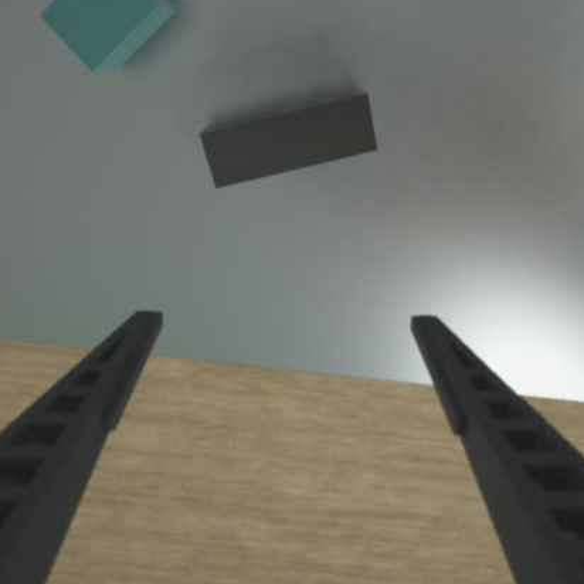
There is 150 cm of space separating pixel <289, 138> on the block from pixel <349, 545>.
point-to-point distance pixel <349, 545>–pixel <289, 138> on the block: 150 cm
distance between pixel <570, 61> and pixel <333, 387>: 111 cm
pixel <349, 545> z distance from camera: 155 cm
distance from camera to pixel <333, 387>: 133 cm
